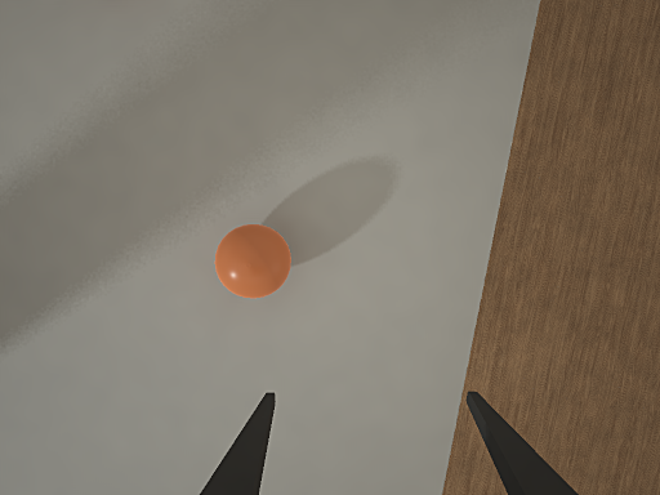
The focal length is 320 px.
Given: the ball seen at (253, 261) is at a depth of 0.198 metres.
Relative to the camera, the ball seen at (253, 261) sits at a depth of 0.198 metres.
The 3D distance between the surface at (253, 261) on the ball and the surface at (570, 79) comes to 1.394 metres.
